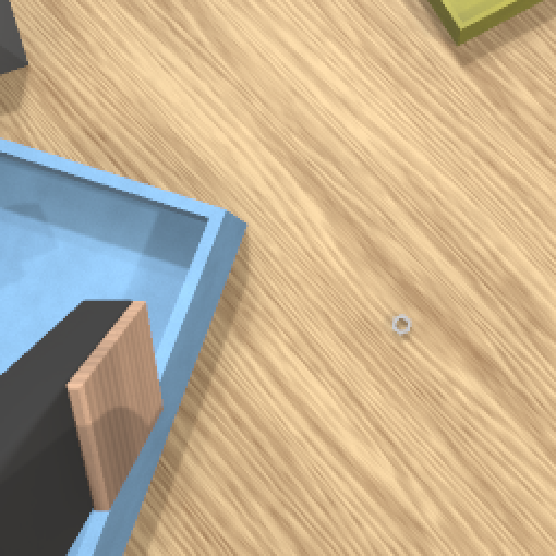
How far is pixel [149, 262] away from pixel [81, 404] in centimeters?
Taking depth into account, pixel [149, 262] and pixel [81, 404] are 27.4 cm apart.

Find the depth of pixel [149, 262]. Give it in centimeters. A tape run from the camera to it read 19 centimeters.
The range from the camera to pixel [149, 262] is 19 cm.

